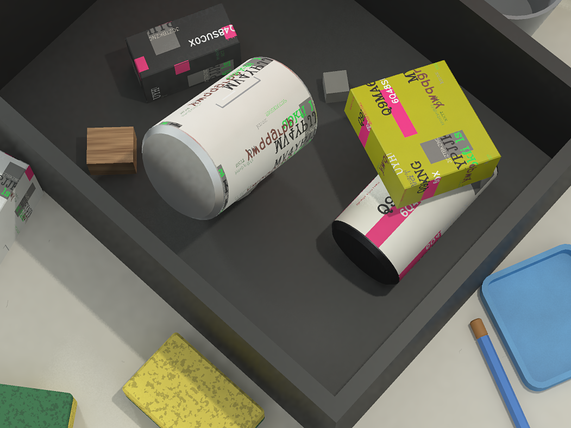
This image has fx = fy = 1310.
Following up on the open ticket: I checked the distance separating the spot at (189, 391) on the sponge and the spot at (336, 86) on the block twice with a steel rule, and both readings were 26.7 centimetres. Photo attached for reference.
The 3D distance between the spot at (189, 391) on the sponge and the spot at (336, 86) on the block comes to 26.7 centimetres.
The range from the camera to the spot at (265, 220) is 101.9 centimetres.
